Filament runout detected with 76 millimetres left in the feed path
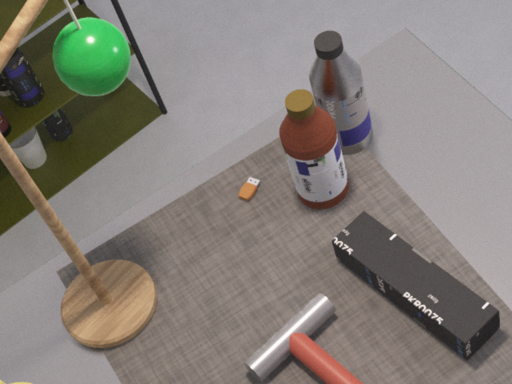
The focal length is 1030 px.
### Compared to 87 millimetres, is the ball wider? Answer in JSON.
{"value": false}

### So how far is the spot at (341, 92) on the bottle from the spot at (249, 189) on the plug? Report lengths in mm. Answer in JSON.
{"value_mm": 165}

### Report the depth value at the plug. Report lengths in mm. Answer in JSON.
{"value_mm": 1203}

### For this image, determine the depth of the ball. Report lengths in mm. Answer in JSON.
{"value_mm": 910}

